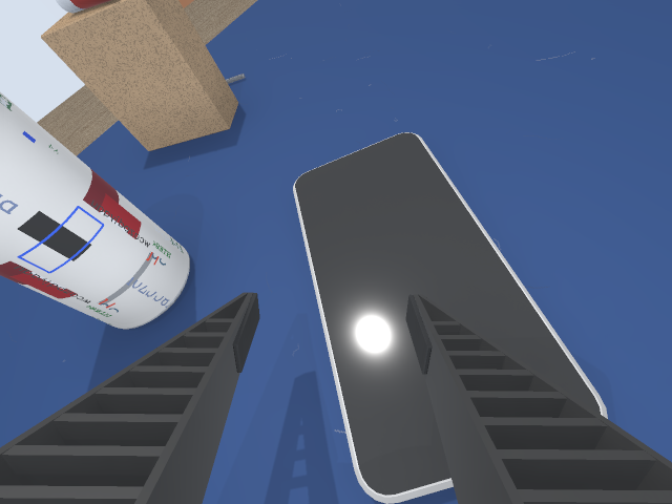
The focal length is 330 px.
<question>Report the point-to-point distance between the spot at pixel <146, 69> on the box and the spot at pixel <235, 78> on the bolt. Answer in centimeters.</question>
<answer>The distance from the spot at pixel <146, 69> on the box to the spot at pixel <235, 78> on the bolt is 9.2 centimeters.</answer>
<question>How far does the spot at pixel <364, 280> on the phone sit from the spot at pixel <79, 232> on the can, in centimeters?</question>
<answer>The distance from the spot at pixel <79, 232> on the can to the spot at pixel <364, 280> on the phone is 11.1 centimeters.</answer>
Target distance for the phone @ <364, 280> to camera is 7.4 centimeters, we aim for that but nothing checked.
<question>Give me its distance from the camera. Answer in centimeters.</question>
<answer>Seen from the camera, the phone @ <364, 280> lies at a depth of 13.6 centimeters.</answer>
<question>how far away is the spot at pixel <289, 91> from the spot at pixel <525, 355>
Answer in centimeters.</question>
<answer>A string stretched from the spot at pixel <525, 355> to the spot at pixel <289, 91> would measure 24.4 centimeters.</answer>
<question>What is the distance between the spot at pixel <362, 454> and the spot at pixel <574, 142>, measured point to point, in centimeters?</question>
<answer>From the spot at pixel <362, 454> to the spot at pixel <574, 142> it is 16 centimeters.</answer>
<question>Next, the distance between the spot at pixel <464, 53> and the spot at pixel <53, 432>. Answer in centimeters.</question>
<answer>The segment joining the spot at pixel <464, 53> and the spot at pixel <53, 432> has a length of 26.6 centimeters.</answer>
